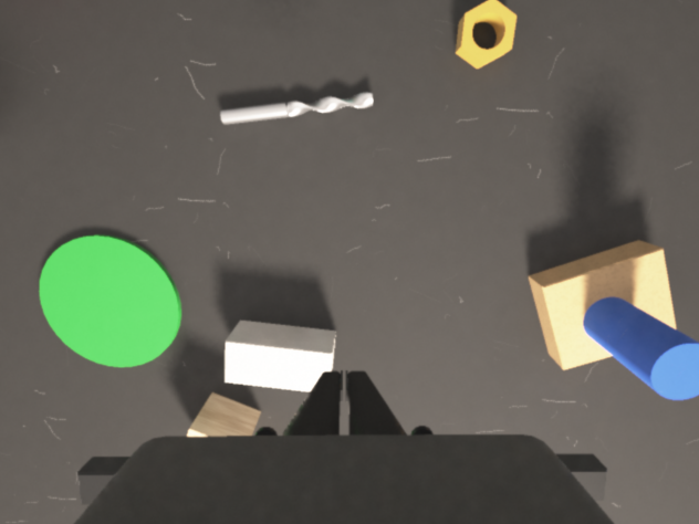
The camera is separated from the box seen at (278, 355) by 231 millimetres.
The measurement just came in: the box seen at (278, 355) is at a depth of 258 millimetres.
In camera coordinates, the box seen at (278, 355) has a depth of 258 millimetres.
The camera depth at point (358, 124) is 248 millimetres.
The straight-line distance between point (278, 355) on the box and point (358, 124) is 162 millimetres.
